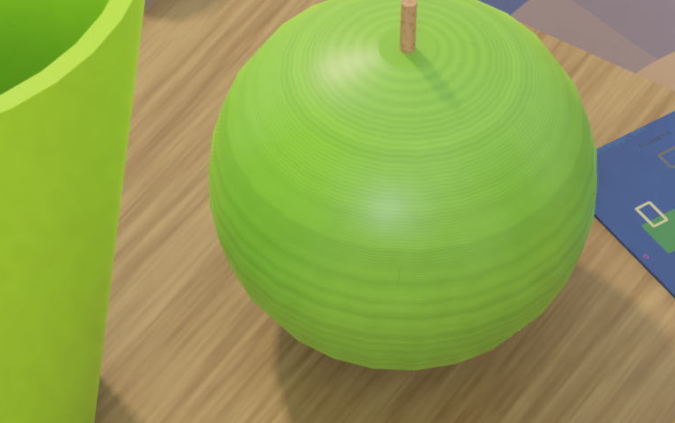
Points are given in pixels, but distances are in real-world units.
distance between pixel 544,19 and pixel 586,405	3.7 inches.
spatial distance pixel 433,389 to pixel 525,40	2.4 inches.
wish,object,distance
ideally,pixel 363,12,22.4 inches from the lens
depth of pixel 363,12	20.9 inches.
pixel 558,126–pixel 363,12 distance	1.4 inches.
